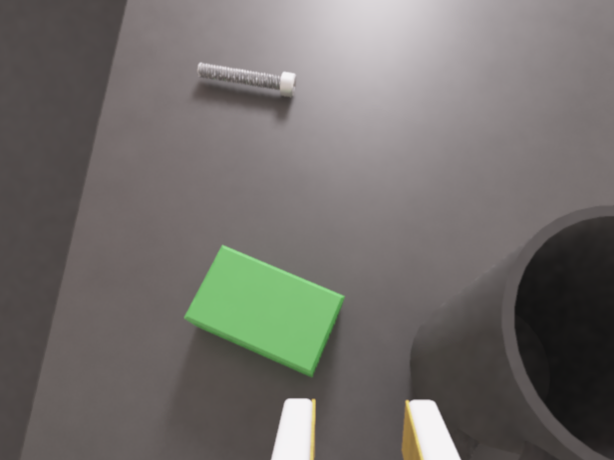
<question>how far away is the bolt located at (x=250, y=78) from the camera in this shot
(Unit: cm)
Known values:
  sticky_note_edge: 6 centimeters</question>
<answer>Approximately 26.3 cm.</answer>
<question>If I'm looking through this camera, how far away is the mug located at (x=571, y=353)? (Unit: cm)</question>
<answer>Approximately 19.2 cm.</answer>
